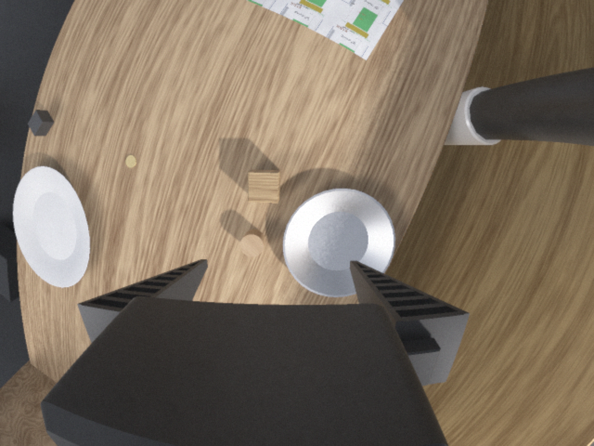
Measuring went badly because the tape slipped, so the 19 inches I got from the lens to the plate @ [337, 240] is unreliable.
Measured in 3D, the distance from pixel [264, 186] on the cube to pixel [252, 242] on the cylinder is 3 inches.
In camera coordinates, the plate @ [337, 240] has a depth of 16 inches.
